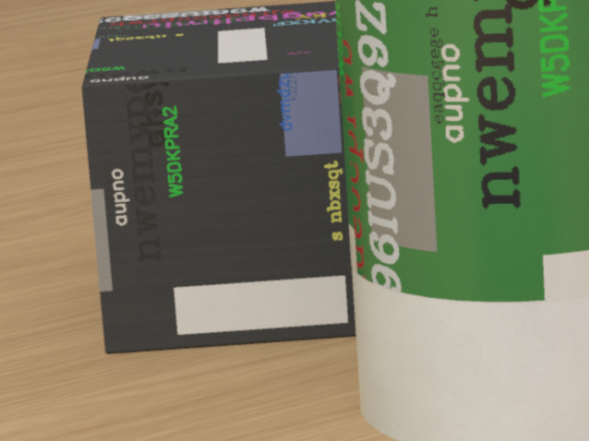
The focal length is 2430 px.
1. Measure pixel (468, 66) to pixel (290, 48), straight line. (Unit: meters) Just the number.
0.14
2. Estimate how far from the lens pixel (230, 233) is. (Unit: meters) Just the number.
0.688
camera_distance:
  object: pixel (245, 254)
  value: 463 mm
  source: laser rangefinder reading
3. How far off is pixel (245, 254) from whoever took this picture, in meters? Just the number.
0.463
